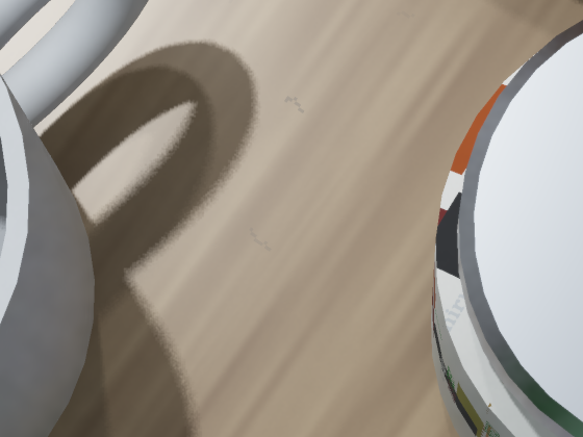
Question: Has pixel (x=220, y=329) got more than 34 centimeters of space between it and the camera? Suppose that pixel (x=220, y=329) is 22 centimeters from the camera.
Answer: No

